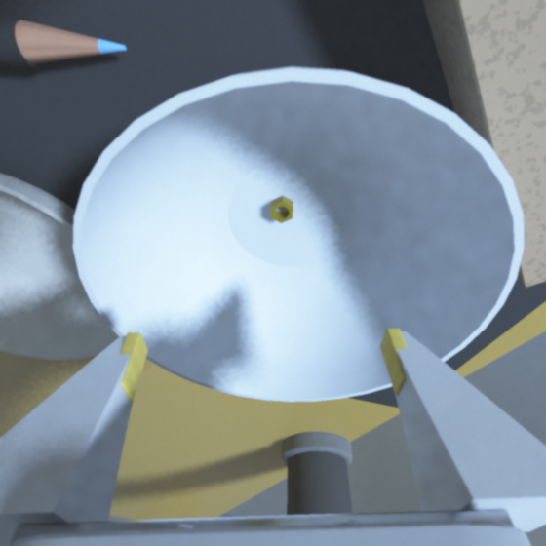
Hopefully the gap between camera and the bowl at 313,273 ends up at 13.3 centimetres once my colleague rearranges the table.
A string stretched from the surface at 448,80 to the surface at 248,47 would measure 8.8 centimetres.
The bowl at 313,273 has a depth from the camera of 22.8 centimetres.
